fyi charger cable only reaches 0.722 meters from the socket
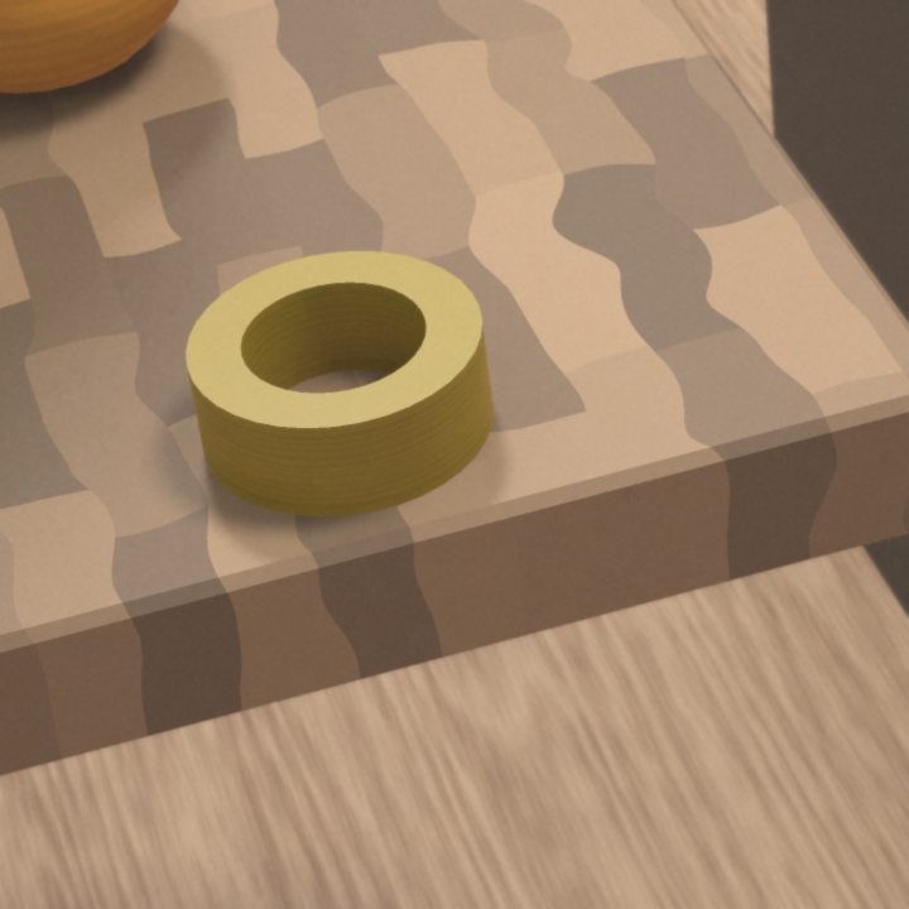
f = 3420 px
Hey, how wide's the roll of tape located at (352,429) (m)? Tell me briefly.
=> Around 0.05 meters, I'd say.
